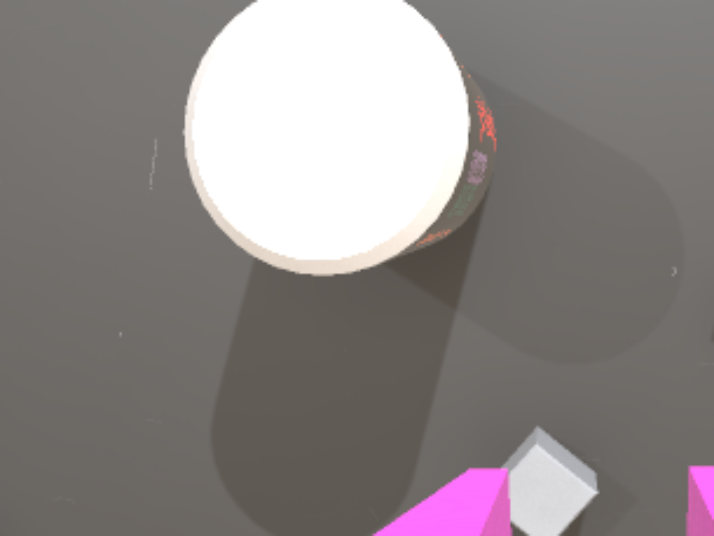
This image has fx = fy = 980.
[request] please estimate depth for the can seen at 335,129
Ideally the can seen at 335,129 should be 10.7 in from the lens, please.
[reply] 9.4 in
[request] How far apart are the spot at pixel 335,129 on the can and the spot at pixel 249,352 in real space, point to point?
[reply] 5.7 in
